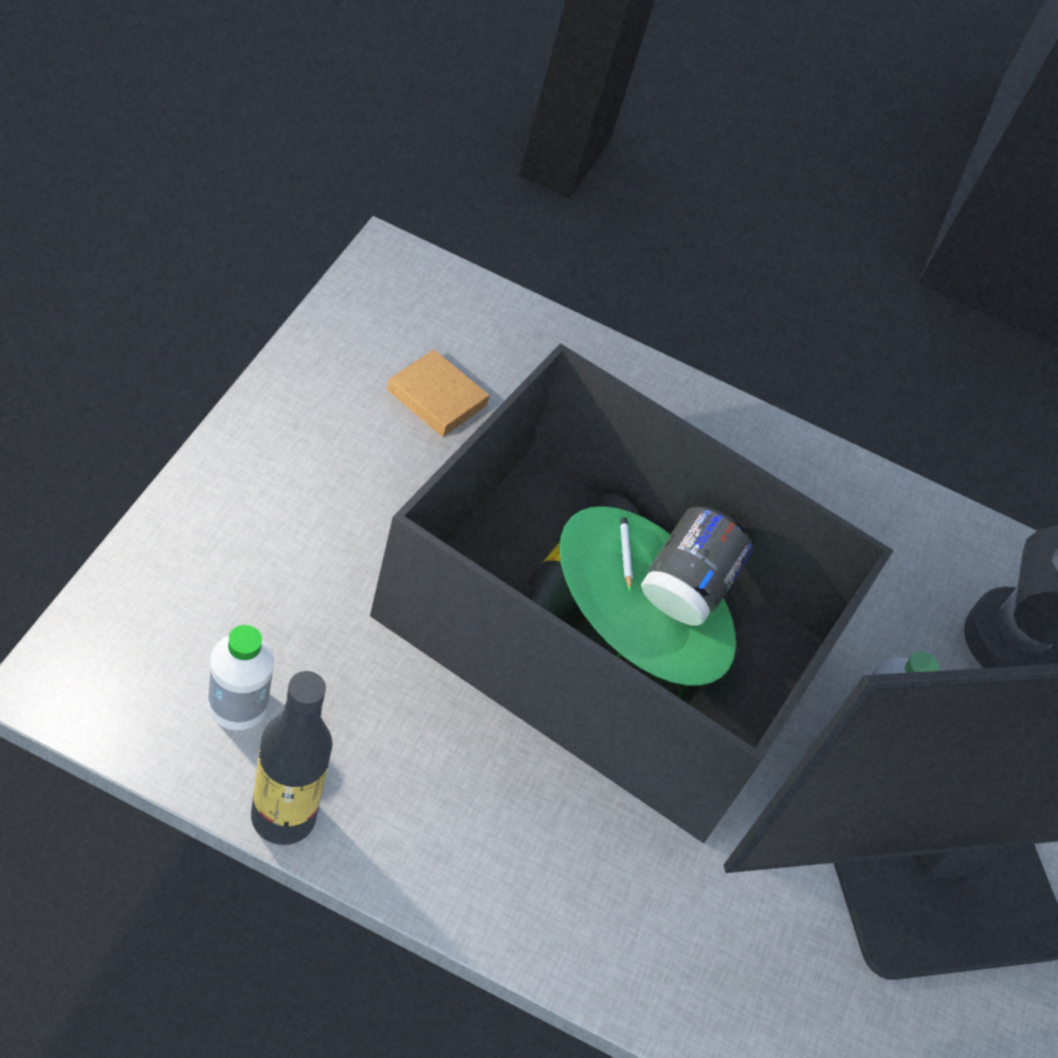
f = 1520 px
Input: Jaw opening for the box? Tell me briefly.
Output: Edge to edge, the box spans 0.09 metres.
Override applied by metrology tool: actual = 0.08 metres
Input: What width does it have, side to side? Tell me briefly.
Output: For the box, the width is 0.08 metres.
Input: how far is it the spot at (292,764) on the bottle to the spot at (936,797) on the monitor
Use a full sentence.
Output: From the spot at (292,764) on the bottle to the spot at (936,797) on the monitor it is 0.46 metres.
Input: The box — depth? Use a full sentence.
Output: The distance between the lens and the box is 1.46 metres.
